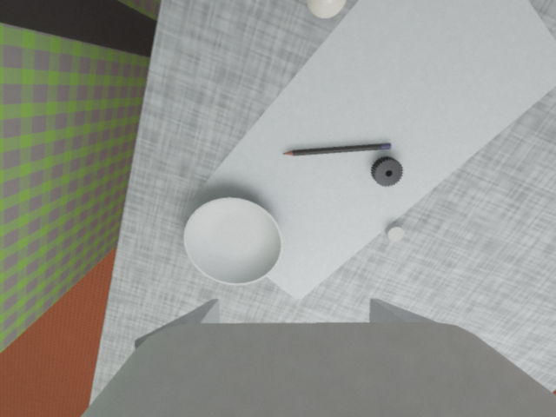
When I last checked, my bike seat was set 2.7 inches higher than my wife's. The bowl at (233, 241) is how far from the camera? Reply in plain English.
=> The z-distance from the camera to the bowl at (233, 241) is 15.9 inches.
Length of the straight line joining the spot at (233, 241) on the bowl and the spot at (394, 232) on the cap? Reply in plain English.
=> As the crow flies, the spot at (233, 241) on the bowl to the spot at (394, 232) on the cap is 8.7 inches.
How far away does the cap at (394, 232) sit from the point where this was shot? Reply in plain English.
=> Measured from the camera, the cap at (394, 232) is 15.1 inches away.
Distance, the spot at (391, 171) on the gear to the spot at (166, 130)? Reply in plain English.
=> Taking depth into account, the spot at (391, 171) on the gear and the spot at (166, 130) are 11 inches apart.
